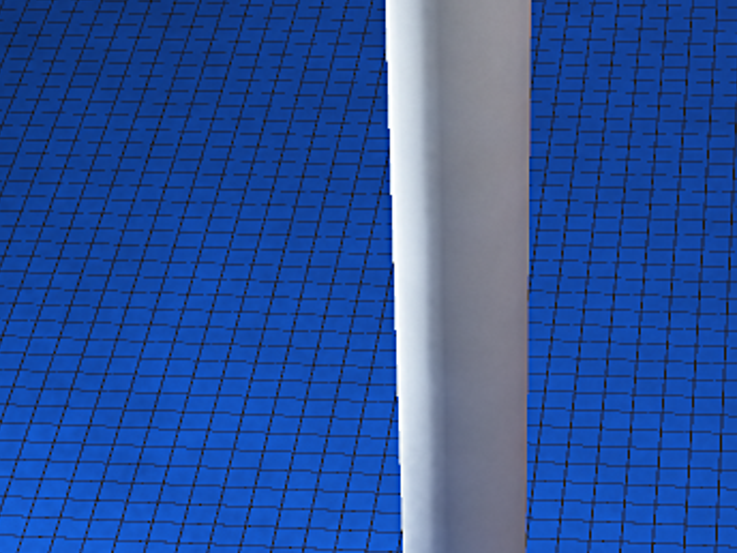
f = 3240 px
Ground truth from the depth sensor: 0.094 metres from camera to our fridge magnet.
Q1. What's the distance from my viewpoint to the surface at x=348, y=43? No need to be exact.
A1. approximately 2.2 metres

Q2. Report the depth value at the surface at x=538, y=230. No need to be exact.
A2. approximately 2 metres

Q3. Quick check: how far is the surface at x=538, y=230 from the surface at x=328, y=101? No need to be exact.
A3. approximately 0.2 metres

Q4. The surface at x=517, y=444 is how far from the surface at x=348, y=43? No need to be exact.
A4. approximately 0.9 metres

